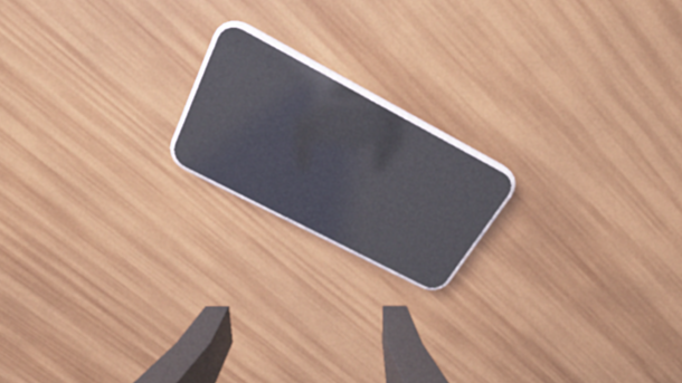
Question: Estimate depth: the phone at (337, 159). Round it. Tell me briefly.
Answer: The phone at (337, 159) sits 21 cm from the camera.

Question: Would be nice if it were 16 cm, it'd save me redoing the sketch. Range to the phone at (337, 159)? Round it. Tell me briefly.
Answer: The distance from the camera to the phone at (337, 159) is 21 cm.

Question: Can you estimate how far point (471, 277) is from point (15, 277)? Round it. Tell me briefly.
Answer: Point (15, 277) and point (471, 277) are 25 cm apart.

